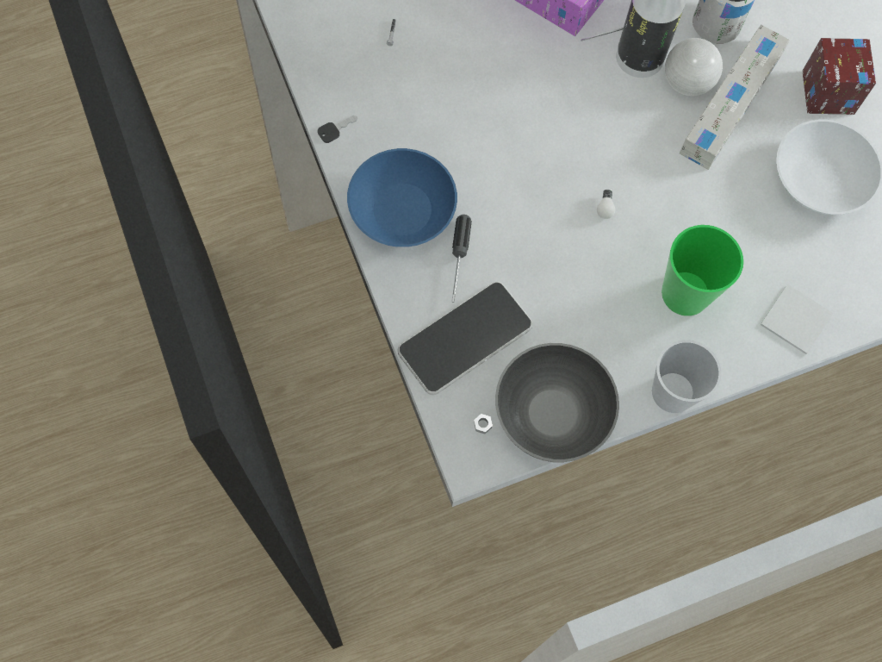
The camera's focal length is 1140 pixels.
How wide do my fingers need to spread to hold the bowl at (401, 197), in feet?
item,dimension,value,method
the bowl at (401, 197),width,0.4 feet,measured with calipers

0.4 feet

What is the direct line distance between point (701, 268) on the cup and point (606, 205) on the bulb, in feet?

0.4 feet

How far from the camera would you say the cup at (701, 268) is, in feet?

4.1 feet

